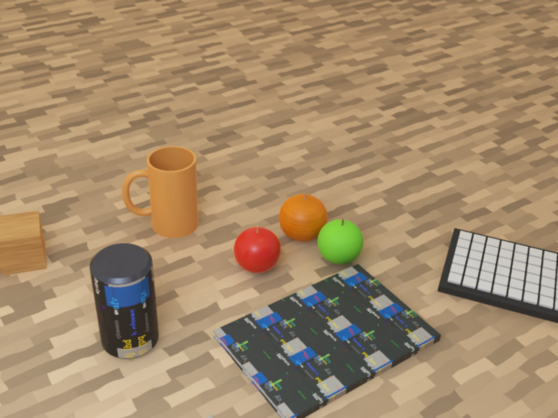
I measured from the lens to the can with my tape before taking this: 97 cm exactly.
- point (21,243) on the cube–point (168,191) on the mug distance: 25.4 cm
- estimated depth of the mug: 121.7 cm
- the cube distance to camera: 115.4 cm
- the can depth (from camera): 97 cm
